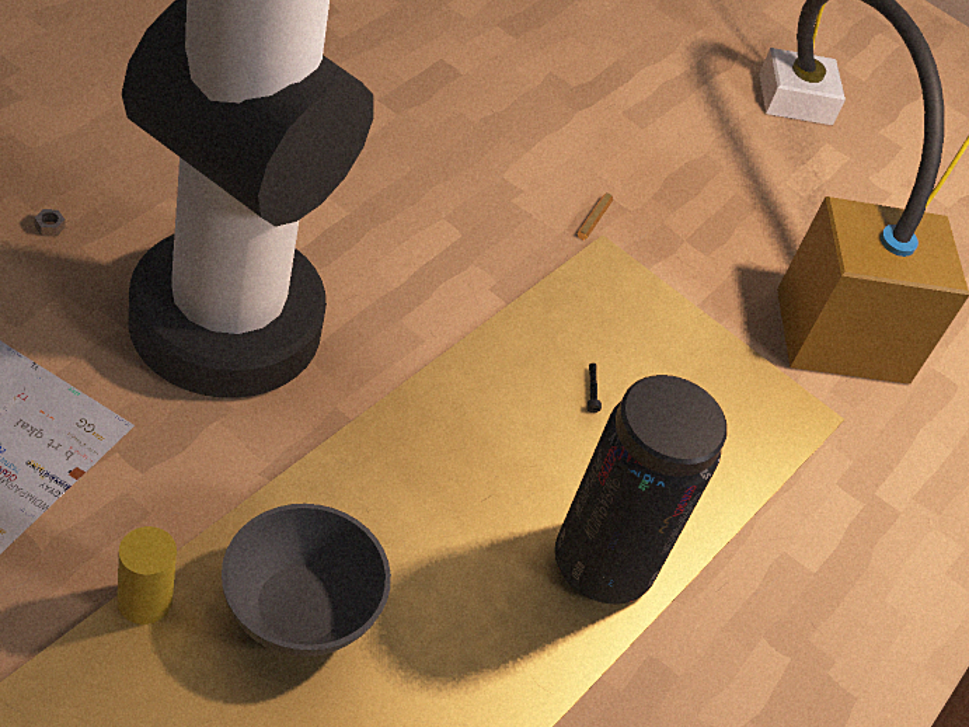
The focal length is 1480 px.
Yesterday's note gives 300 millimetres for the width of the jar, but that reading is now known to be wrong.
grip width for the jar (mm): 61
